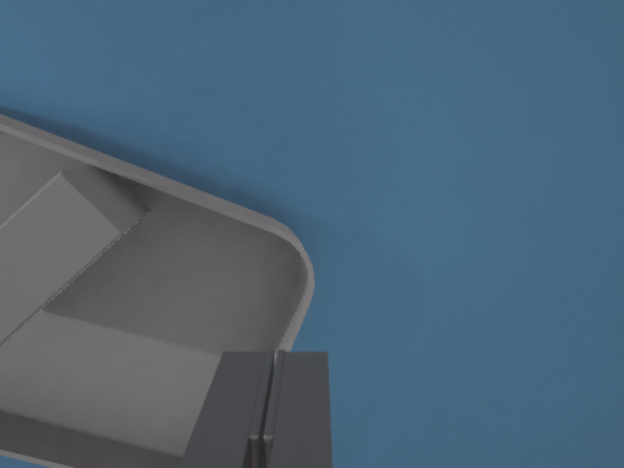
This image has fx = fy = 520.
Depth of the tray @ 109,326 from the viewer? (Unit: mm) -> 216
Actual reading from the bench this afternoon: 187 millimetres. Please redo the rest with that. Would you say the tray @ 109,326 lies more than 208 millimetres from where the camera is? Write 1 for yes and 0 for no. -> 0
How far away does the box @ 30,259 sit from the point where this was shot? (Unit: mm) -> 136
